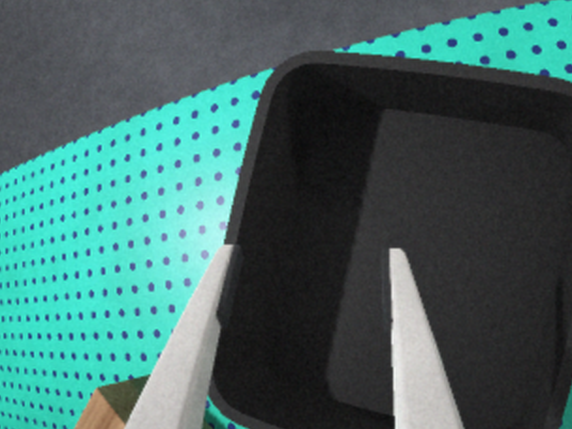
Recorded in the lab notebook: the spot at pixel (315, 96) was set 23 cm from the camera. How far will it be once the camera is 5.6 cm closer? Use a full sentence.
It works out to 17.4 cm.
